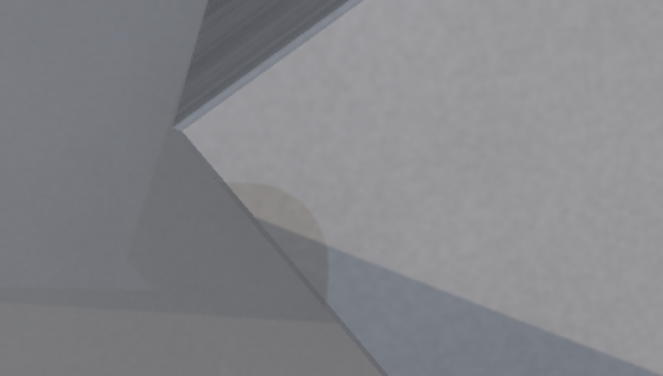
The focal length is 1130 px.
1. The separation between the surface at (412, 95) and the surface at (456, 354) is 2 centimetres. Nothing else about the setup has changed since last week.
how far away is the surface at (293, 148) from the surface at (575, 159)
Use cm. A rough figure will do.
Straight line: 2 centimetres.
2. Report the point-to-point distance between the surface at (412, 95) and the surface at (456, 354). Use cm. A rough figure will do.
You said it's 2 centimetres.
